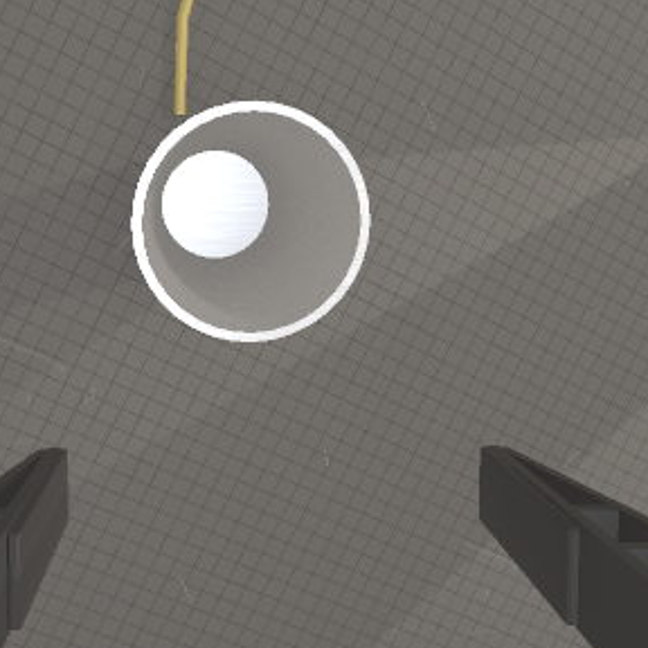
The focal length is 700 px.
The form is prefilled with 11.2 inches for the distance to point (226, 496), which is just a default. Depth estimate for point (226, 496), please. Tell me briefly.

About 13.2 inches.

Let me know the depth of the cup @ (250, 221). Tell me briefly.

12 inches.

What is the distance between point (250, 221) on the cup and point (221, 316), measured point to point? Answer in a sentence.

It comes to 3.3 inches.

